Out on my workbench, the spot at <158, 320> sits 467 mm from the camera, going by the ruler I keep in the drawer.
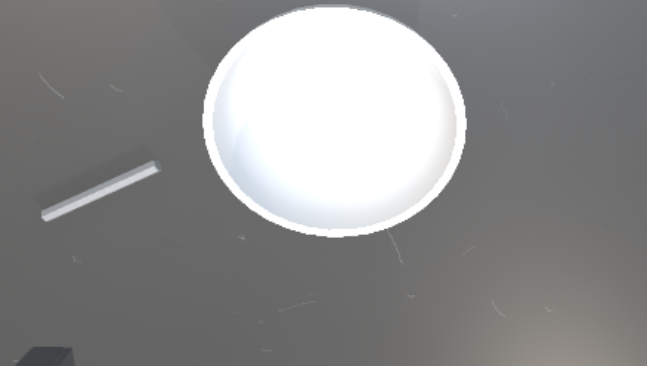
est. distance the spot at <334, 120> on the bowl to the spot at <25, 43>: 150 mm.
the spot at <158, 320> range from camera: 467 mm.
